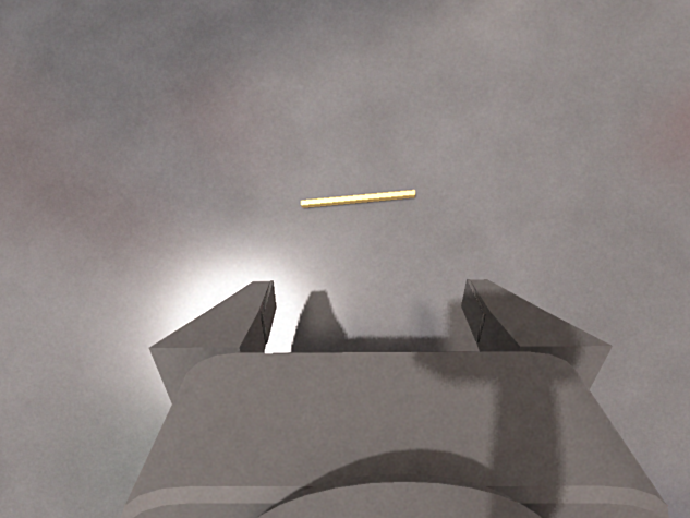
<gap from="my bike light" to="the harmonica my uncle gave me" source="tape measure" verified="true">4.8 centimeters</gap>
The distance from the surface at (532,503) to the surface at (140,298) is 23.5 centimeters.
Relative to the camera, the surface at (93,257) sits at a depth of 24.1 centimeters.
